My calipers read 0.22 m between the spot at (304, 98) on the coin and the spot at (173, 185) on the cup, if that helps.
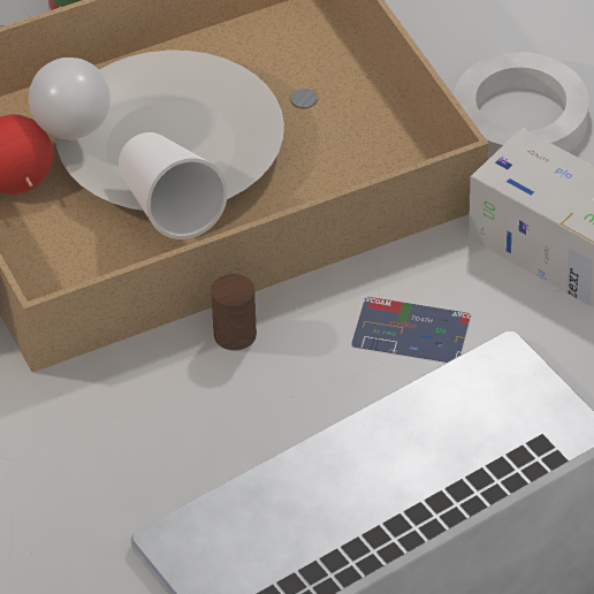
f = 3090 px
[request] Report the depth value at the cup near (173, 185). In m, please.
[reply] 3.37 m
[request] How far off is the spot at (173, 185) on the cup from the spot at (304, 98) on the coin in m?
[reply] 0.22 m
